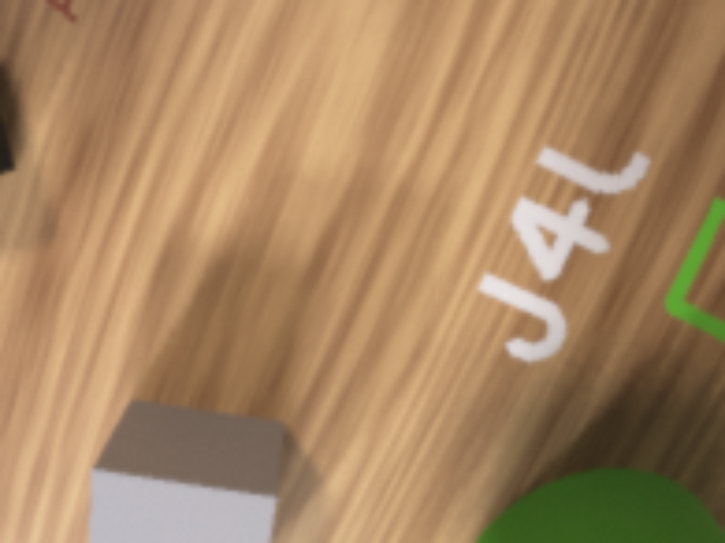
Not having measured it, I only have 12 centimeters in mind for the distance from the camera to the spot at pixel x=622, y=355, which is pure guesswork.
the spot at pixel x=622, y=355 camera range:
17.8 centimeters
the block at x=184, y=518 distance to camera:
14.5 centimeters
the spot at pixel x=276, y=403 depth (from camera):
17.7 centimeters
